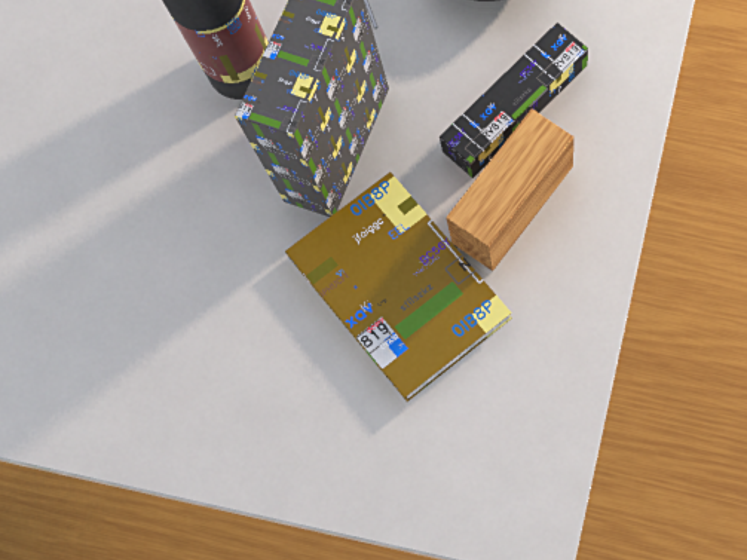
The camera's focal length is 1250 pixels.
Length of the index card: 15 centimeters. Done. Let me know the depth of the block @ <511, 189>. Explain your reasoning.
True size ≈ 15.8 cm
Edge pixels: (464, 250), (559, 127)
Size in pixels = √((559 - 464)² + (250 - 127)²) = 155 px
Depth = focal length · true size / size in pixels = 1250 · 15.8 / 155 = 127.4 cm
